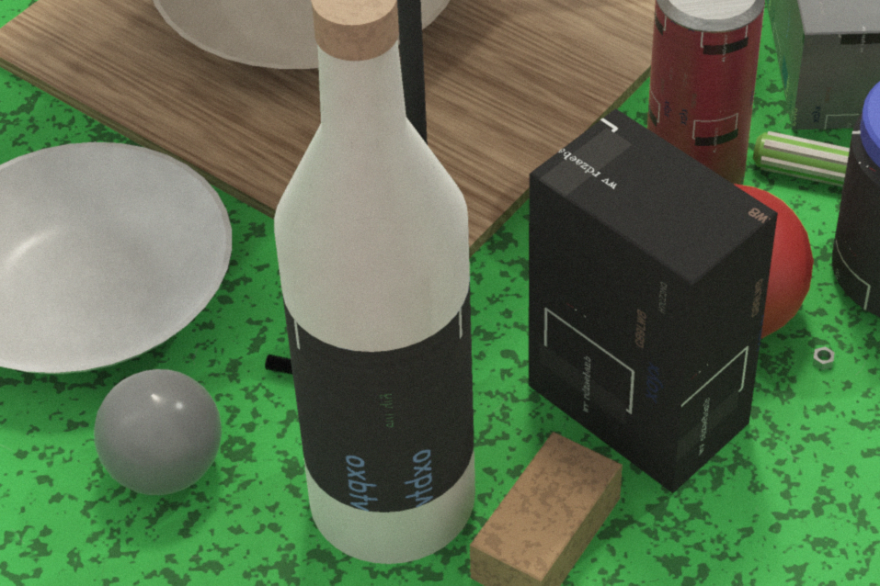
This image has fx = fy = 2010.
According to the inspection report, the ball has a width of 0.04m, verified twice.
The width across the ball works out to 0.04m.
